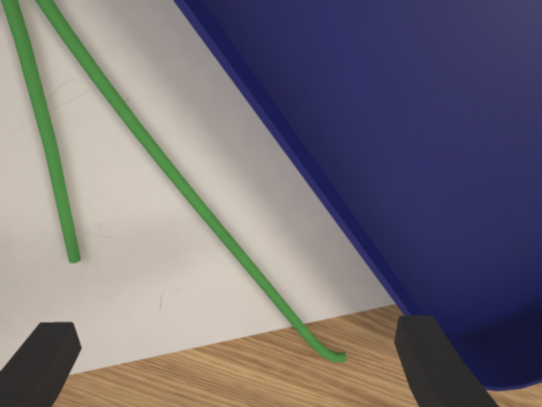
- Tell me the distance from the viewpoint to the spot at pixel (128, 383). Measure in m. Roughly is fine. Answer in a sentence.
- The spot at pixel (128, 383) sits 0.24m from the camera.
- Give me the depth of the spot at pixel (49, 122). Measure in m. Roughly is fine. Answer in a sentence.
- Along the camera's viewing axis, the spot at pixel (49, 122) is 0.17m out.
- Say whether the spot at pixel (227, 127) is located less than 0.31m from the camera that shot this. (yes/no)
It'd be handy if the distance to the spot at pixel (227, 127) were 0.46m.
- yes
